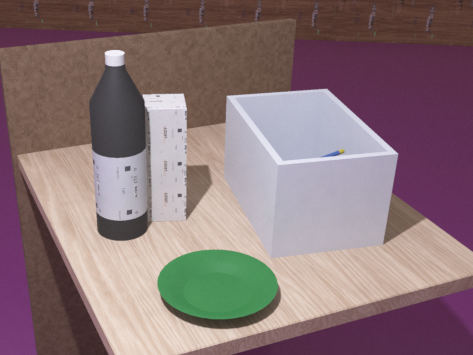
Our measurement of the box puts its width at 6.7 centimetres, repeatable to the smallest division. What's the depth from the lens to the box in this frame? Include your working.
Physical span ≈ 6.7 cm (from the question)
Edges: (146, 158), (186, 156)
Span in pixels = √((186 - 146)² + (158 - 156)²) = 40 px
Focal length ≈ 730 px
Depth = focal length · physical span / span in pixels = 730 · 6.7 / 40 = 122.3 cm
